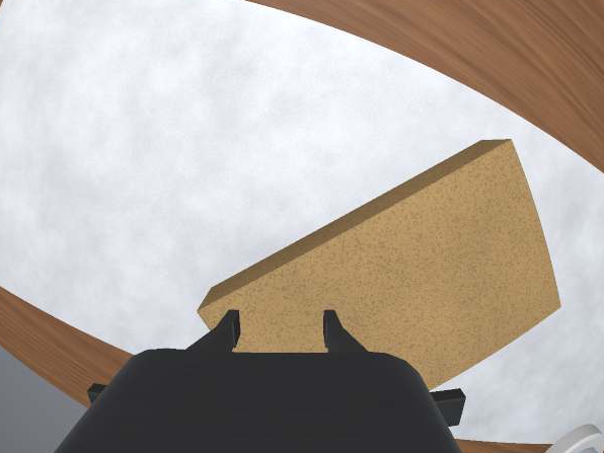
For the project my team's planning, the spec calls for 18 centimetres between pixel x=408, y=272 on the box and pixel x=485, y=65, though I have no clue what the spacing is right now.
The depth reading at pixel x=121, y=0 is 16.8 centimetres.
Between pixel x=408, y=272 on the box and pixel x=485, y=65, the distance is 13.3 centimetres.
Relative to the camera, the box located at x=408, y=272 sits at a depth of 16.7 centimetres.
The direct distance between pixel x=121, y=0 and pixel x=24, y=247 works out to 17.7 centimetres.
